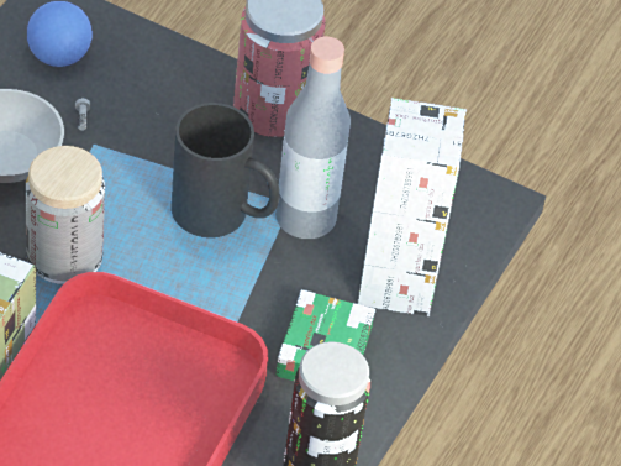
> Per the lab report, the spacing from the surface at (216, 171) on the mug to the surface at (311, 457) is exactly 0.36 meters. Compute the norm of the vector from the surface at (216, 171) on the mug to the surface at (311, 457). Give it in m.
0.36
